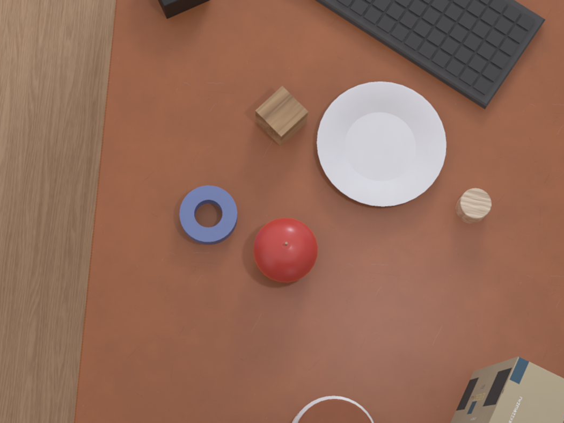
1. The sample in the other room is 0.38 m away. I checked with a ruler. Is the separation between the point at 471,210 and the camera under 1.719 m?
Yes.
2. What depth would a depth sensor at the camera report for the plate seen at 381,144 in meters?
1.252
